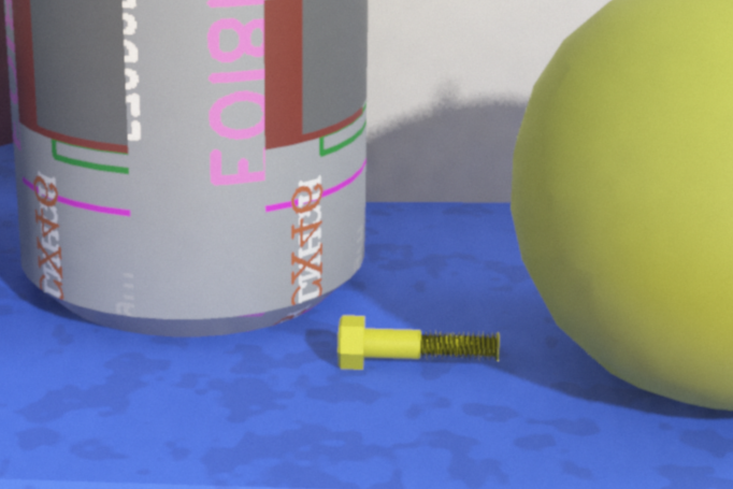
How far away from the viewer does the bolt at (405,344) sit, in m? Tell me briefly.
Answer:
Close to 0.29 metres.
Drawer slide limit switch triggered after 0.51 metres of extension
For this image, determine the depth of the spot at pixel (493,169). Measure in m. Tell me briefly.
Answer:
About 0.36 metres from the camera.
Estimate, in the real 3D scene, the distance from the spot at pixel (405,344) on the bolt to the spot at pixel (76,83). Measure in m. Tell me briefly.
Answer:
It comes to 0.07 metres.
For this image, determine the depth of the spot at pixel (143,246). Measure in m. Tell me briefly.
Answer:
About 0.29 metres.
